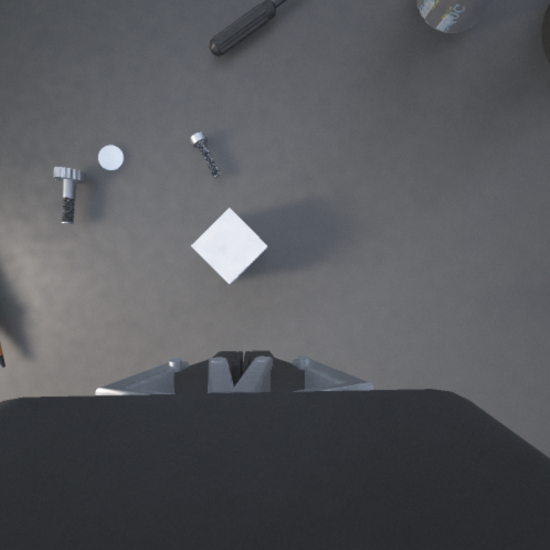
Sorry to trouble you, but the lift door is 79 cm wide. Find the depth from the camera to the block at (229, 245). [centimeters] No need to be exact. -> 19 cm.
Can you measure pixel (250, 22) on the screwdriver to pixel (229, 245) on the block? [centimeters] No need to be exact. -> 16 cm.
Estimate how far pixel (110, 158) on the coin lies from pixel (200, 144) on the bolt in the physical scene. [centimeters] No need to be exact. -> 7 cm.
